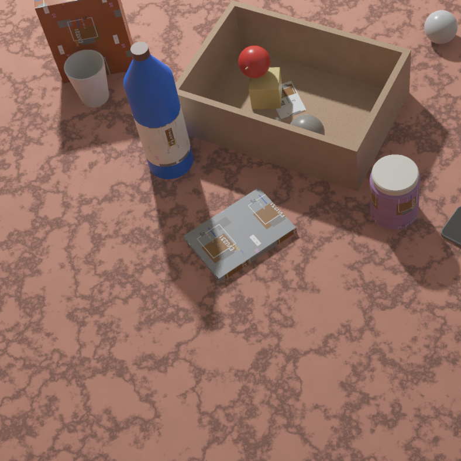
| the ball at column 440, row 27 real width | 0.2 ft. |
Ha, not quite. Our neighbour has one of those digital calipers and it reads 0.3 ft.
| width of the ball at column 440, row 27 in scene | 0.3 ft. |
